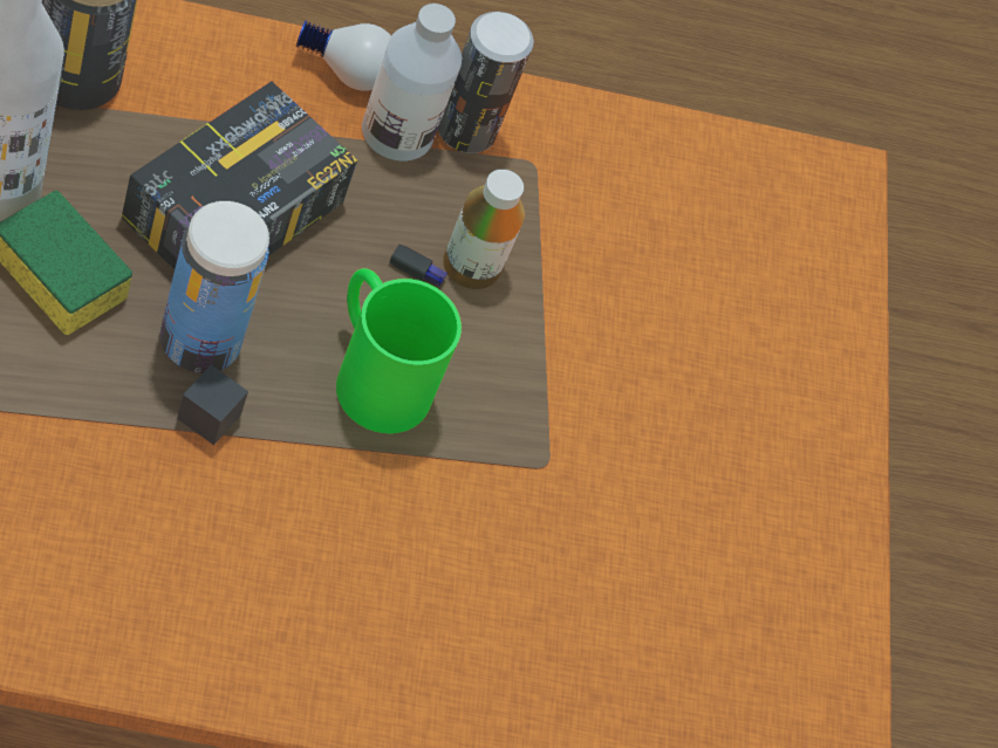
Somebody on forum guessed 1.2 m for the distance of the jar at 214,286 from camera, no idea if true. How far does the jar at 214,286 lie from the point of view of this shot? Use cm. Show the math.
True size ≈ 6.4 cm
Opposite edges: (174, 275), (255, 299)
Size in the image = √((255 - 174)² + (299 - 275)²) = 84 px
Focal length ≈ 2560 px
Distance = focal length · true size / size in the image = 2560 · 6.4 / 84 = 195.0 cm
